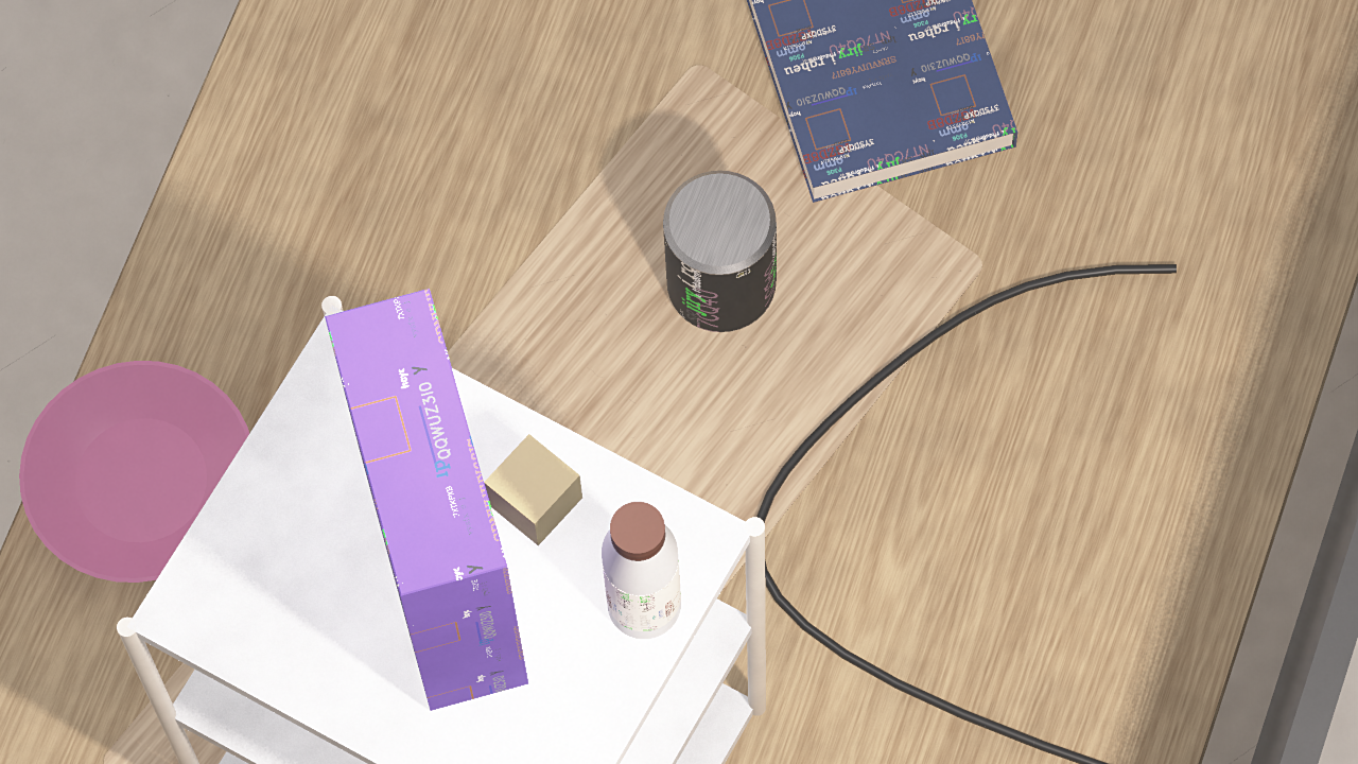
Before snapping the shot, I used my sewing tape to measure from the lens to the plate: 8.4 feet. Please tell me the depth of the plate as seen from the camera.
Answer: 8.4 feet
